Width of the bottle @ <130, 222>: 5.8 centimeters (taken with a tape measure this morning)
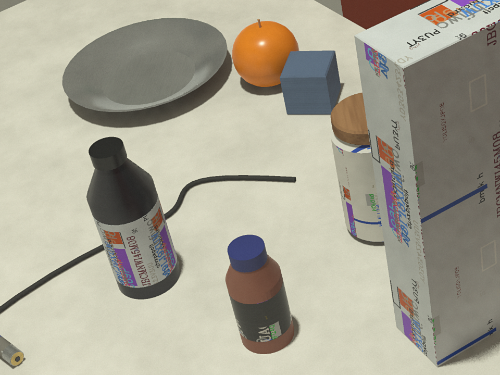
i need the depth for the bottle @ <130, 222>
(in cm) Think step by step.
Real size ≈ 5.8 cm, as given
Opposite edges: (96, 228), (161, 206)
Size in pixels = sqrt((161 - 96)^2 + (228 - 206)^2) = 69 px
Focal length ≈ 1080 px
Depth = focal length * real size / size in pixels = 1080 * 5.8 / 69 = 90.8 cm
